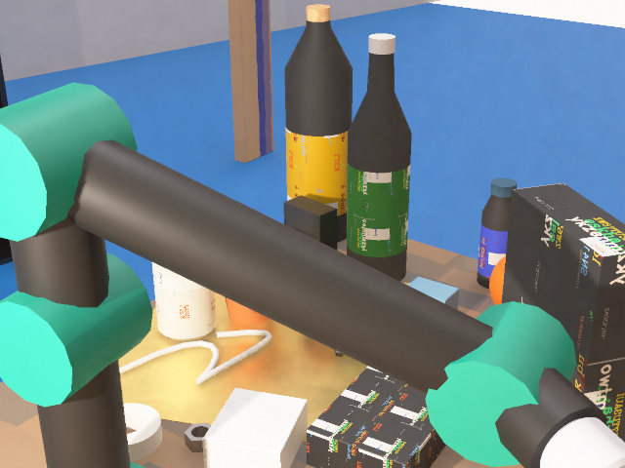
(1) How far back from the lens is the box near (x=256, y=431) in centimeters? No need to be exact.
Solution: Around 80 cm
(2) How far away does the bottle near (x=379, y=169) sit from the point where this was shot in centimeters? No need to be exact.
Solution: Around 106 cm
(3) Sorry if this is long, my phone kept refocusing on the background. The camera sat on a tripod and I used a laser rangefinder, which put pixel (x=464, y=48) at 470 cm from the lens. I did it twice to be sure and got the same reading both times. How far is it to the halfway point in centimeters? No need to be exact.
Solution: 235 cm
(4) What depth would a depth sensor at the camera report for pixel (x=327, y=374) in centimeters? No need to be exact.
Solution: Around 94 cm
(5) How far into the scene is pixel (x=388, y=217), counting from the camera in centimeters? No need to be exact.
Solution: Around 108 cm
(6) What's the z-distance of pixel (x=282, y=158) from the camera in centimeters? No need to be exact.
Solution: Around 324 cm
